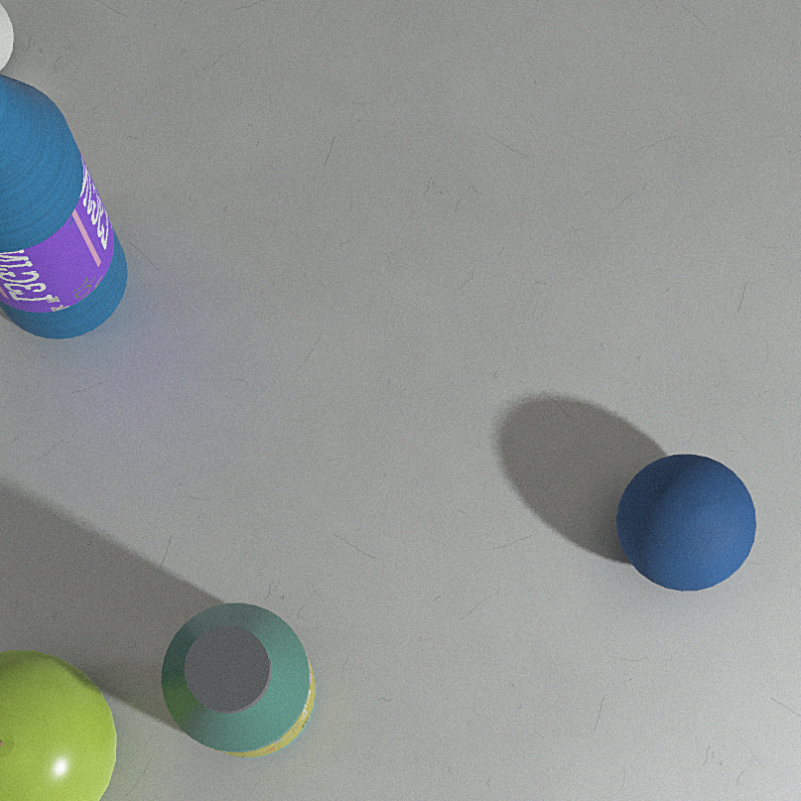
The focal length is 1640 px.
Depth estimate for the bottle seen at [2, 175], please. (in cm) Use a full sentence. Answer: The camera is separated from the bottle seen at [2, 175] by 56.9 centimeters.
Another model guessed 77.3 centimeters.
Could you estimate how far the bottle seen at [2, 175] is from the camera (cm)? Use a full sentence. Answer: The range from the camera to the bottle seen at [2, 175] is 56.9 centimeters.
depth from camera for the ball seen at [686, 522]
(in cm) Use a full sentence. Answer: The scene depth at the ball seen at [686, 522] is 65 centimeters.
